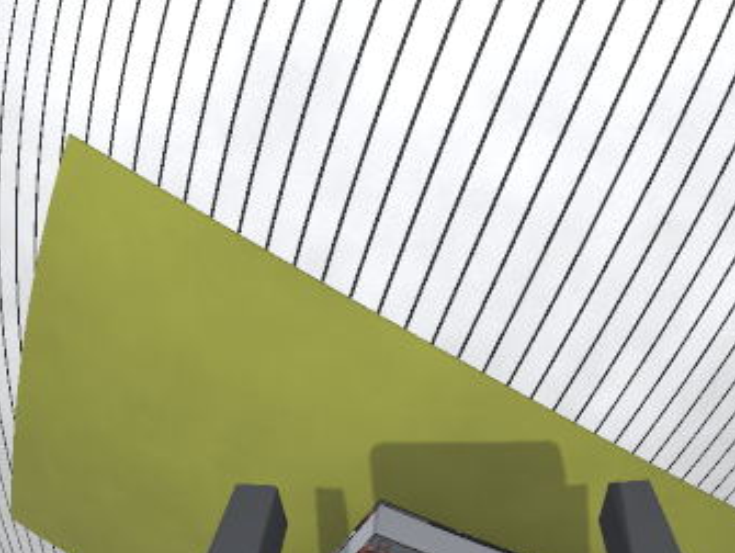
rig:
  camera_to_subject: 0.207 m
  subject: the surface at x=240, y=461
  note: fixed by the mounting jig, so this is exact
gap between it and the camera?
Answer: 0.207 m
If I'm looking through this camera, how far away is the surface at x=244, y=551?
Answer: 0.098 m
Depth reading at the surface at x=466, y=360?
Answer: 0.174 m
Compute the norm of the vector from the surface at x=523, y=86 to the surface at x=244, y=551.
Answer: 0.124 m
